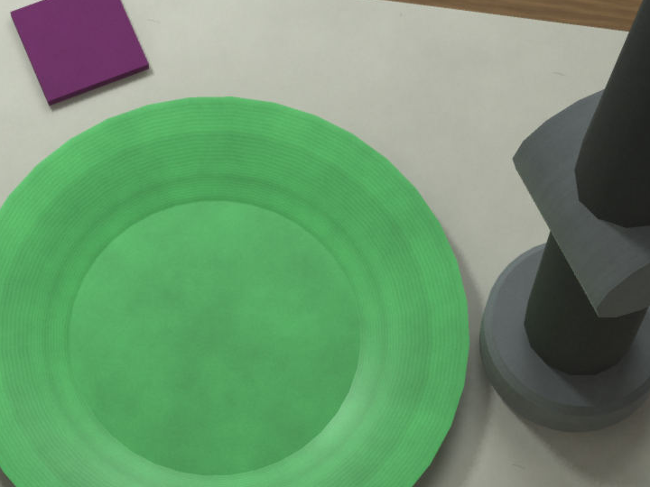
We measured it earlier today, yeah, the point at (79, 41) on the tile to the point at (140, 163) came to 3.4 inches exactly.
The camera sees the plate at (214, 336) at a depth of 52.8 inches.
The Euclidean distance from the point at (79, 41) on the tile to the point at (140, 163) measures 3.4 inches.
